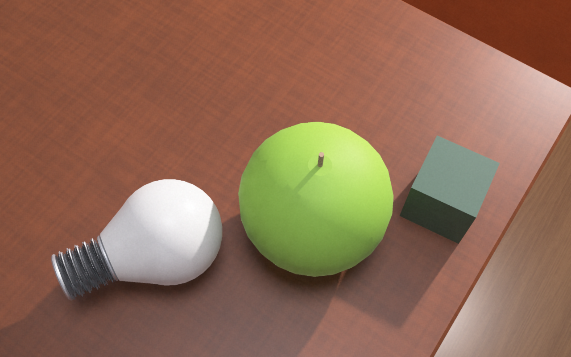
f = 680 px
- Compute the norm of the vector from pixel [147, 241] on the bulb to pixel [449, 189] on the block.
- roughly 0.158 m
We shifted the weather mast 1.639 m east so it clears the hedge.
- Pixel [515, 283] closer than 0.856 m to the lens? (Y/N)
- N
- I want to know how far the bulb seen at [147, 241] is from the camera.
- roughly 0.326 m
